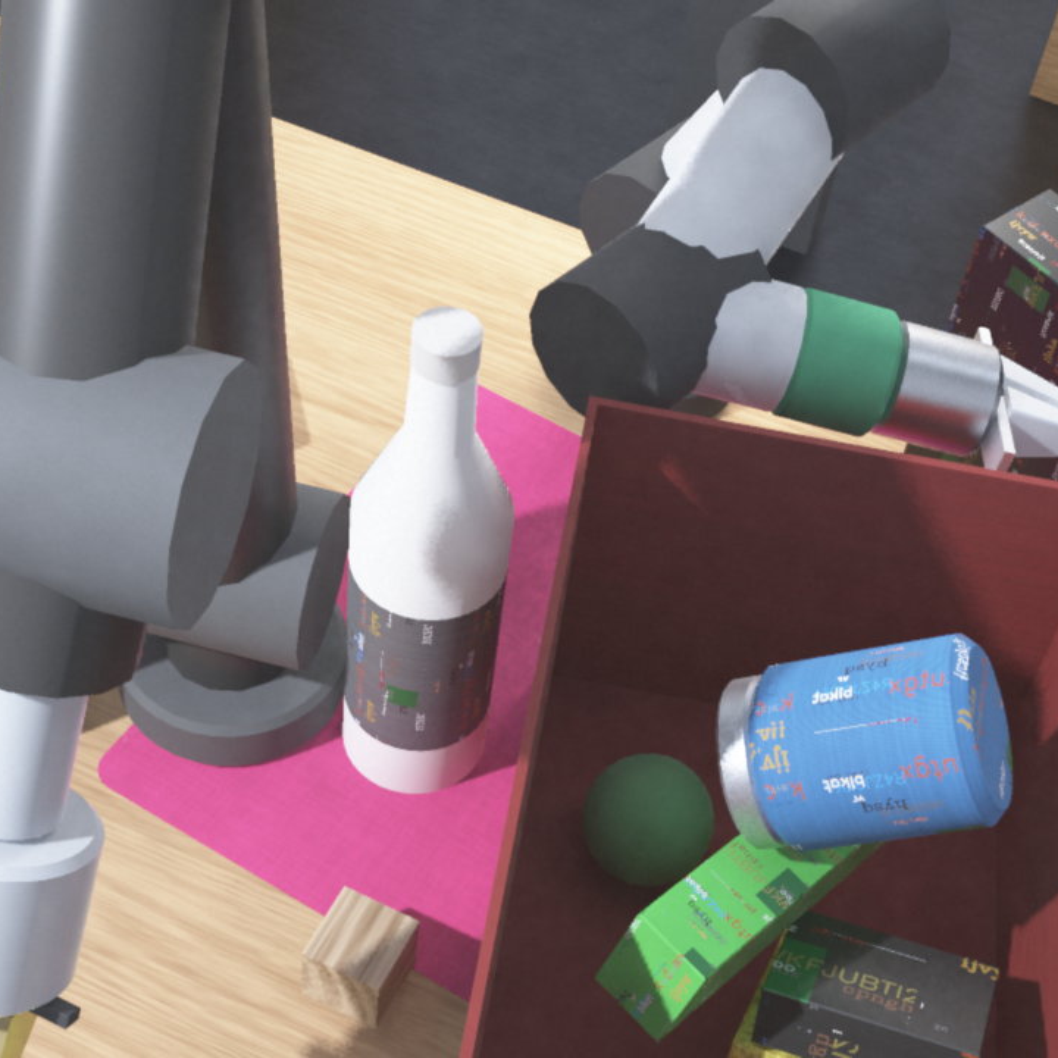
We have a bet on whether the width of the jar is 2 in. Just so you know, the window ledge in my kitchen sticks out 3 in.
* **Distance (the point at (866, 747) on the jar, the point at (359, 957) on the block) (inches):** 11
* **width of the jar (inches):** 3
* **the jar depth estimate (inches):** 32
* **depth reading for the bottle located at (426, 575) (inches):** 35
